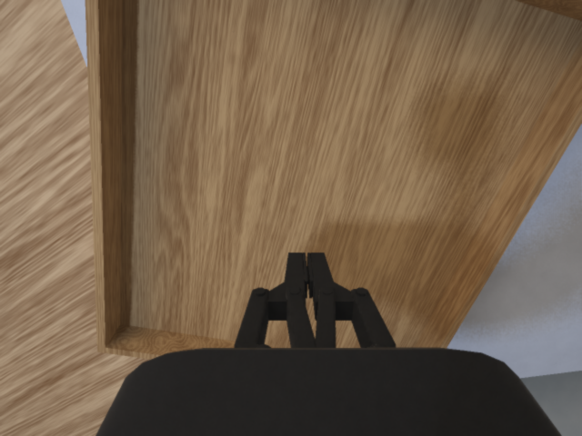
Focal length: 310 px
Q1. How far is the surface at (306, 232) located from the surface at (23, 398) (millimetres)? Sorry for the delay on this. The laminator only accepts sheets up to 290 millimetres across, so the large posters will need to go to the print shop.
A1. About 352 millimetres.

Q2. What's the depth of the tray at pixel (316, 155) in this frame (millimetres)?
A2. About 225 millimetres.

